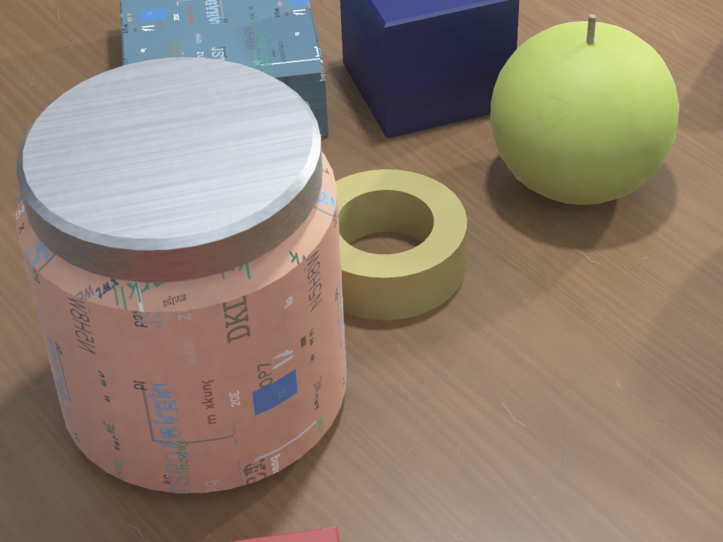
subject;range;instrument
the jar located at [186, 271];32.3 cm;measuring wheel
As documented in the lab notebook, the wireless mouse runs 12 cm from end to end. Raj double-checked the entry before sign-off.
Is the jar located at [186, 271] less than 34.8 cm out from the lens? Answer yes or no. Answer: yes
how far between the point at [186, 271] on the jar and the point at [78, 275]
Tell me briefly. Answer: Straight line: 2.6 cm.
